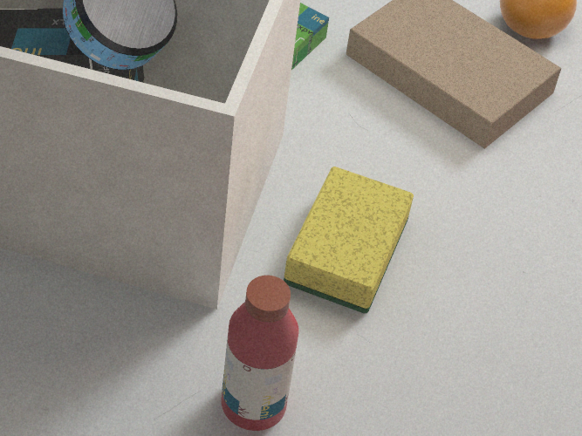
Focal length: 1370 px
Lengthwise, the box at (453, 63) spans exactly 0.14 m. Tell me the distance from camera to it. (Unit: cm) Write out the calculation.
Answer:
True span ≈ 14.0 cm, as given
Edge pixels: (378, 9), (528, 112)
Span in the image = √((528 − 378)² + (112 − 9)²) = 182 px
Depth = focal length × true span / span in the image = 1370 × 14.0 / 182 = 105.4 cm
